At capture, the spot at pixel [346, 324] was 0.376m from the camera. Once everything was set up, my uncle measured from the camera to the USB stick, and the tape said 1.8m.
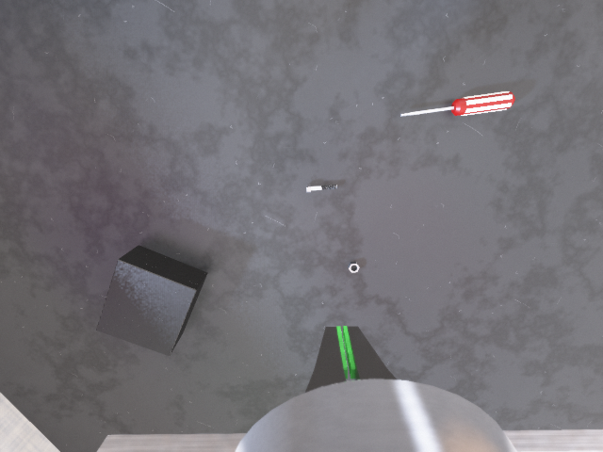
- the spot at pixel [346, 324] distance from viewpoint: 0.376m
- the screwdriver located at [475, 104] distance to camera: 0.284m
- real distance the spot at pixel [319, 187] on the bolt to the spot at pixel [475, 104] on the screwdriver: 0.17m
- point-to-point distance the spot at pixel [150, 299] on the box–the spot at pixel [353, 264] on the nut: 0.229m
